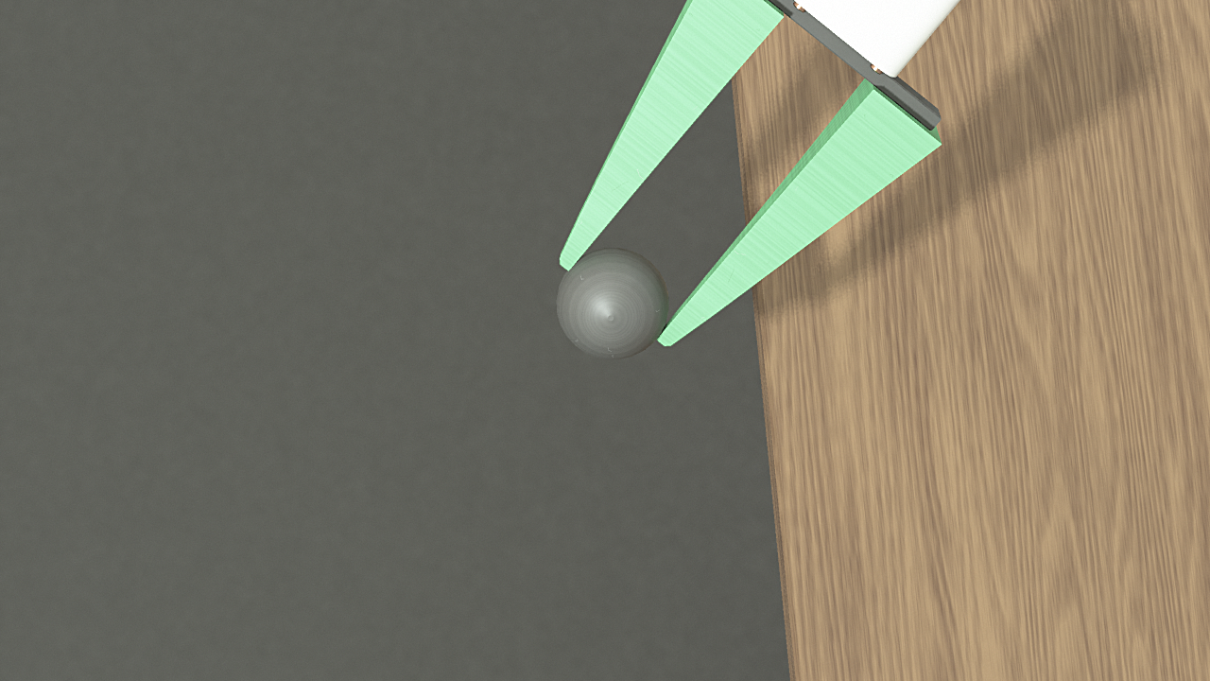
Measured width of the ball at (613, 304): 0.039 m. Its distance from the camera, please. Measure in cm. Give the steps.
True size ≈ 3.9 cm (your figure)
Edge pixels: (557, 304), (667, 304)
Size in the image = 667 − 557 = 110 px
Focal length ≈ 3210 px
Distance from the camera = focal length × true size ÷ size in the image = 3210 × 3.9 ÷ 110 = 113.8 cm
